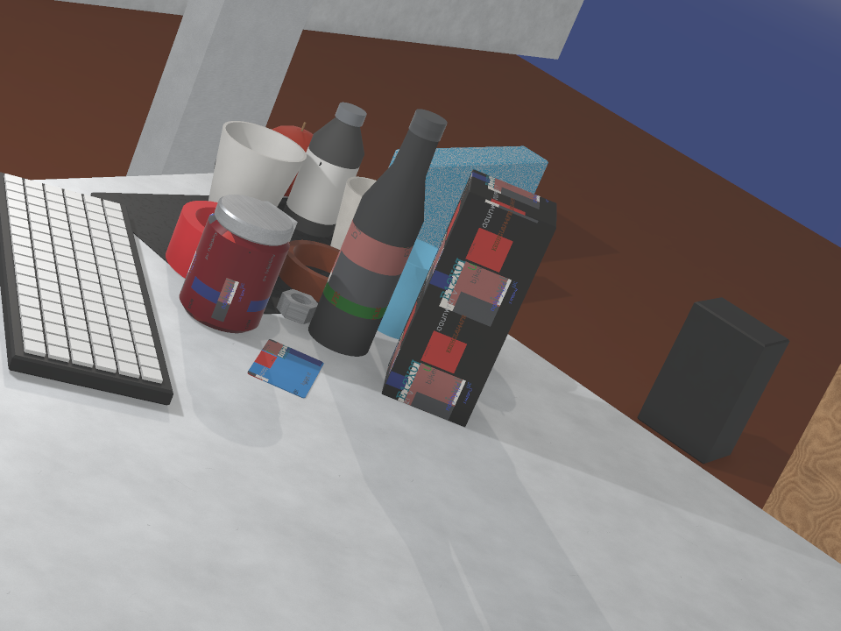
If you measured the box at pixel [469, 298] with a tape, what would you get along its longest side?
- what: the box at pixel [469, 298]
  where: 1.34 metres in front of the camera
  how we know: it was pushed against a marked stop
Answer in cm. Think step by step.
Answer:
Distance from the camera ≈ 134.0 cm (given)
Endpoints: (423, 409), (519, 187)
Size in pixels = sqrt((519 - 423)^2 + (409 - 187)^2) = 242 px
Focal length ≈ 1820 px
Real size = distance from the camera * size in pixels / focal length = 134.0 * 242 / 1820 = 17.8 cm
